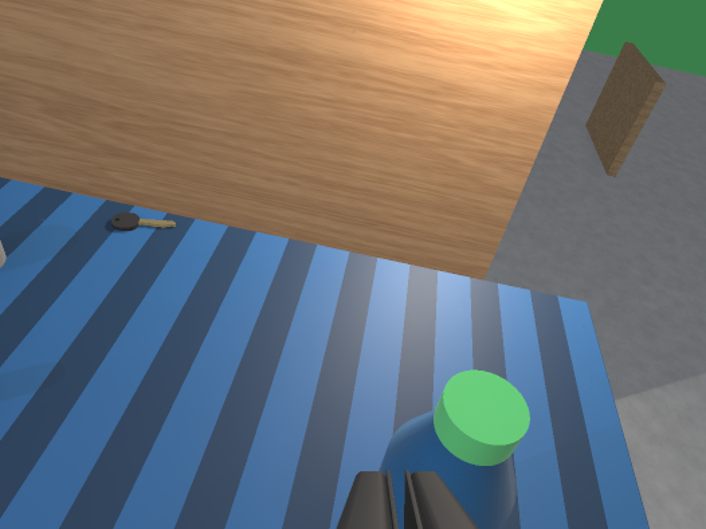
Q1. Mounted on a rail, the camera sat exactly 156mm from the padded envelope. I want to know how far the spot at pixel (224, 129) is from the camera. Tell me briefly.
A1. Somewhere near 801mm.

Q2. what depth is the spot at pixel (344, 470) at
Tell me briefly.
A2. About 306mm.

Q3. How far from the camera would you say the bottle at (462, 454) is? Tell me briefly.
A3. Depth: 173mm.

